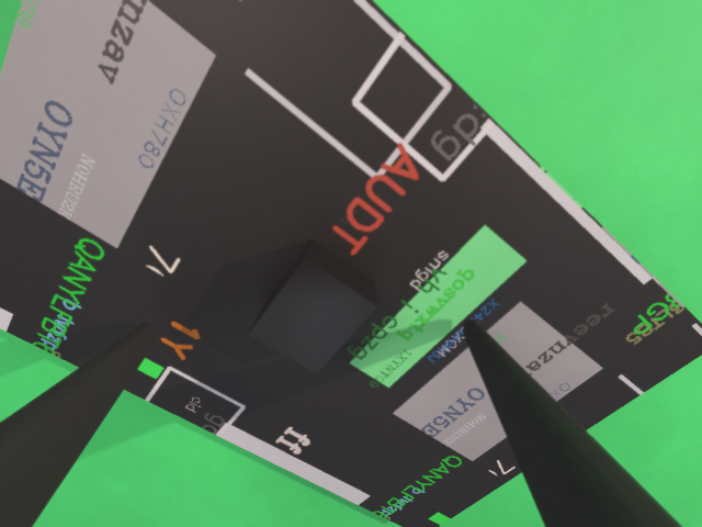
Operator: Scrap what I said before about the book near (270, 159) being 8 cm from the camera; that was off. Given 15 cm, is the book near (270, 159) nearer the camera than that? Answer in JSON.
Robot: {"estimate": true}
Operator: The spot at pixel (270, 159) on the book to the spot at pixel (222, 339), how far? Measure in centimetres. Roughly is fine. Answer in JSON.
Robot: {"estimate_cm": 7}
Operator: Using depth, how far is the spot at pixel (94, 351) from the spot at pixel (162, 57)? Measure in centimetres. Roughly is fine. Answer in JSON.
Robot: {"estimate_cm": 11}
